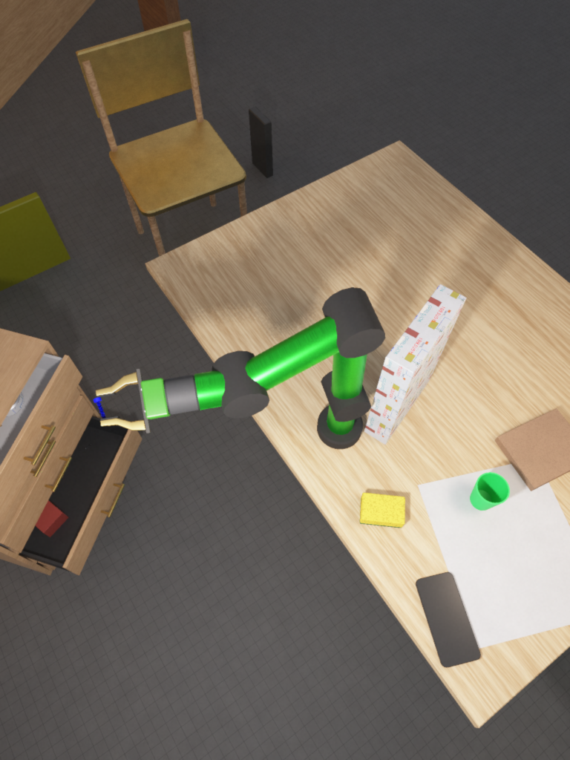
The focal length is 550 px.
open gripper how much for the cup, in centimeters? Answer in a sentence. The span of the cup from edge to edge is 8 centimetres.
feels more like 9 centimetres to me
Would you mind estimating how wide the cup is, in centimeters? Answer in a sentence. For the cup, the width is 8 centimetres.
